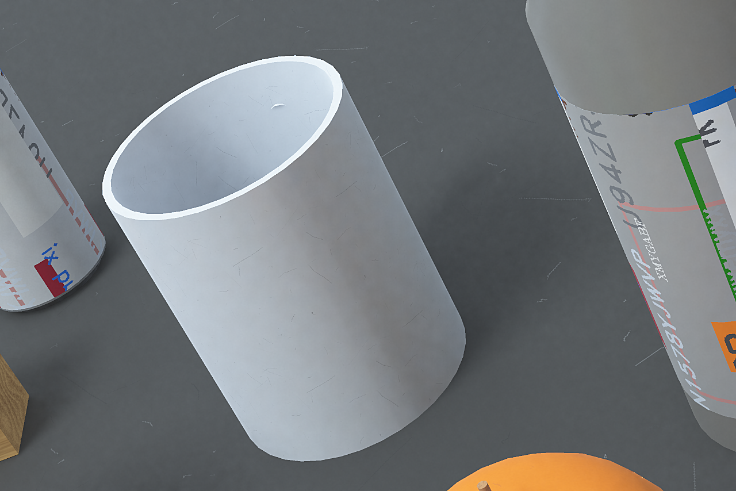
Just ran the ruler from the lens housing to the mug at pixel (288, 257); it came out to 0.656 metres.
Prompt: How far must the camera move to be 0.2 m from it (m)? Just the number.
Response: 0.456

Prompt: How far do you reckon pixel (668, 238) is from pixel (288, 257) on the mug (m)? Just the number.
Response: 0.154

